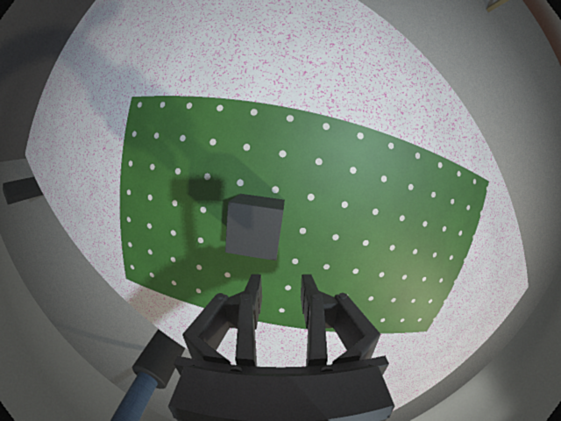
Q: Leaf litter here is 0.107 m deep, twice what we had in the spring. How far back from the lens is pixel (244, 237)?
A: 0.176 m
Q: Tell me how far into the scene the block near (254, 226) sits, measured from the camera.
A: 0.173 m
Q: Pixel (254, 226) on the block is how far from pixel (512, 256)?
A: 0.477 m
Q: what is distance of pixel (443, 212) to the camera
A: 0.209 m
